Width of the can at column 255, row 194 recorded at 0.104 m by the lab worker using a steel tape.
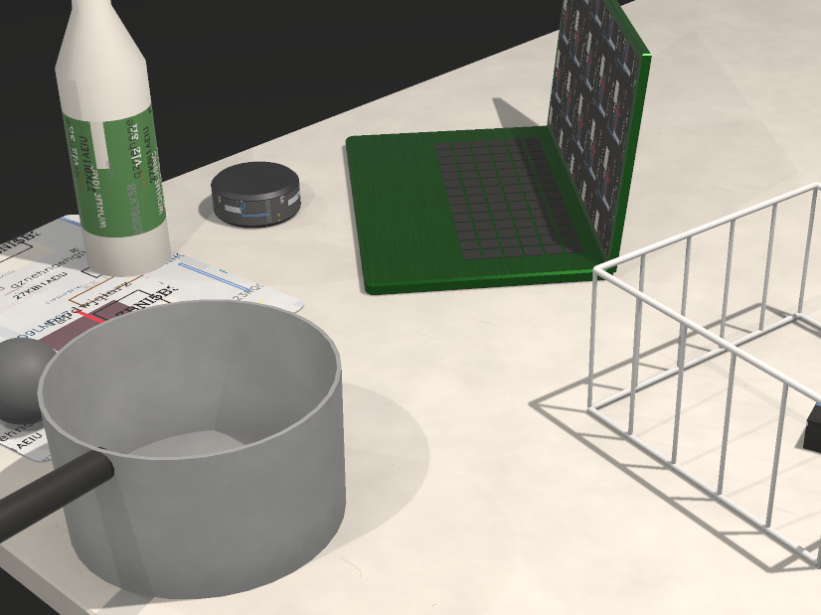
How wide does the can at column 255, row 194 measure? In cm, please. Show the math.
Real span = 10.4 cm (as stated)
There's nothing to calculate: the width is 10.4 cm.
